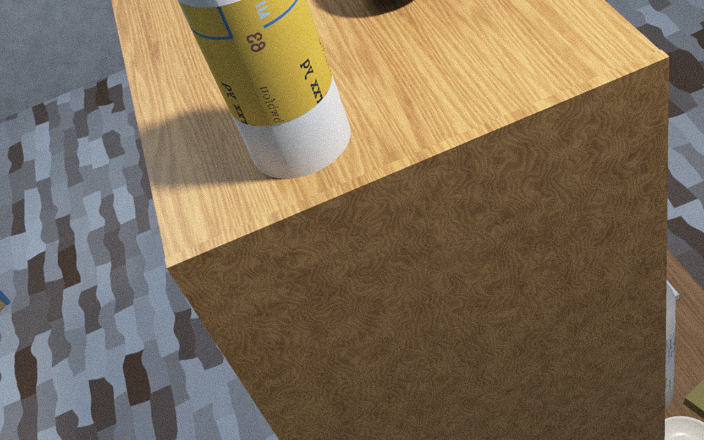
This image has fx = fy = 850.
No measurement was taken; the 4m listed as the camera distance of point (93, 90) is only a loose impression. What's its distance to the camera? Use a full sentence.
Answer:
The range from the camera to point (93, 90) is 3.594m.
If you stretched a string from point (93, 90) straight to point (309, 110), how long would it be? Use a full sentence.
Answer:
The direct distance between point (93, 90) and point (309, 110) works out to 3.357m.
